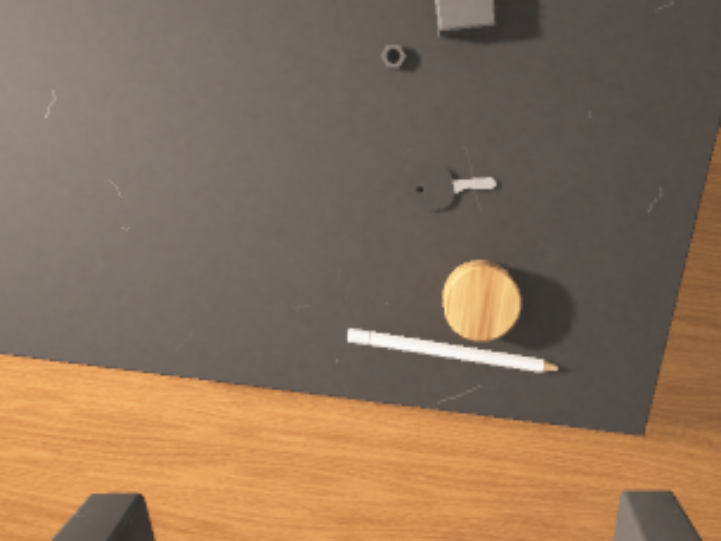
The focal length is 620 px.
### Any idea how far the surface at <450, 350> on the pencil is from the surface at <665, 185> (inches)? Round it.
It comes to 7 in.

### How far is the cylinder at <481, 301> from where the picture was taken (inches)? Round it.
It's roughly 15 in from the lens.

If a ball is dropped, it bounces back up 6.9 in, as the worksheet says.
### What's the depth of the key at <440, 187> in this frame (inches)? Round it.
Estimated at 16 in.

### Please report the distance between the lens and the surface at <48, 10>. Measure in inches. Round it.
Close to 16 in.

